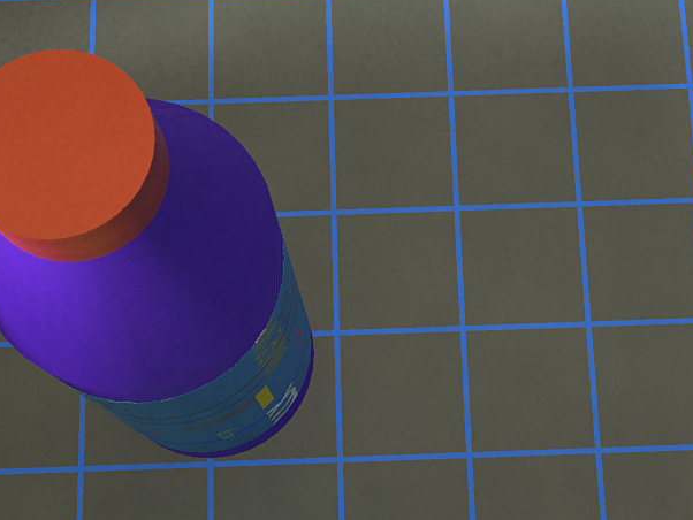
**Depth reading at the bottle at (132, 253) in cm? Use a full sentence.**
Seen from the camera, the bottle at (132, 253) lies at a depth of 20.8 cm.

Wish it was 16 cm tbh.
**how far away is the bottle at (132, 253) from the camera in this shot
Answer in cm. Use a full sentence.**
Along the camera's viewing axis, the bottle at (132, 253) is 20.8 cm out.

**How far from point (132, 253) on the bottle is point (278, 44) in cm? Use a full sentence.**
Taking depth into account, point (132, 253) on the bottle and point (278, 44) are 18.6 cm apart.

